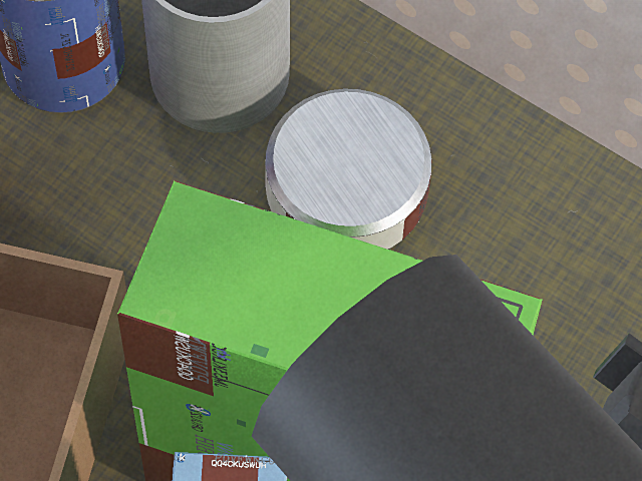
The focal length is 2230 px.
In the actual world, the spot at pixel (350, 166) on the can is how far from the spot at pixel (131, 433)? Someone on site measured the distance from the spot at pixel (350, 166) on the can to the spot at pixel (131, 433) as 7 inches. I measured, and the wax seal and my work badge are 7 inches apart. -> 7 inches
